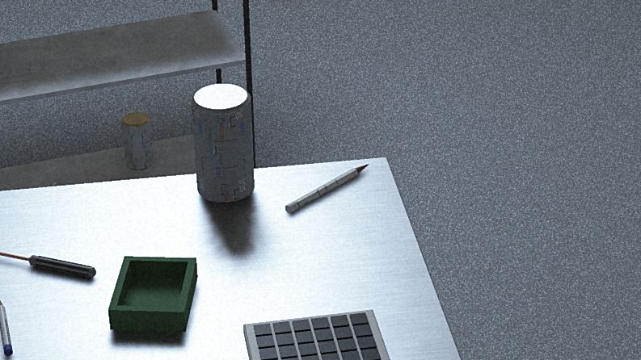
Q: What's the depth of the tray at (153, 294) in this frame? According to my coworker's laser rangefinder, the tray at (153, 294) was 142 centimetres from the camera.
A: It's 142 centimetres away.
